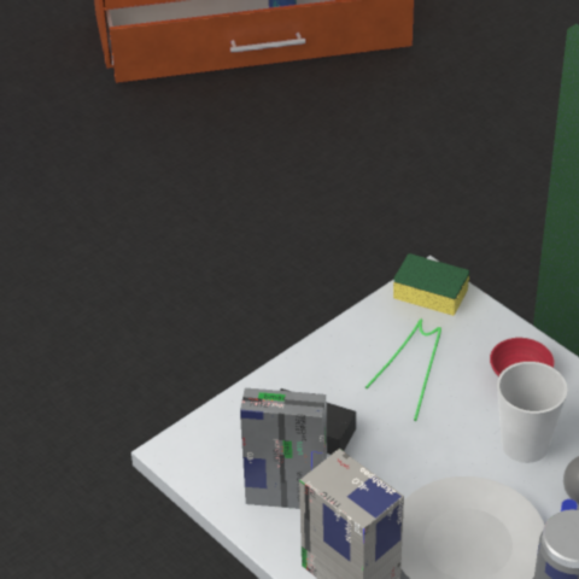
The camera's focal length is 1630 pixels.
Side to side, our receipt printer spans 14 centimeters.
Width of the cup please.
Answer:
8 centimeters, roughly.
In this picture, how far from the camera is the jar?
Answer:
181 centimeters.
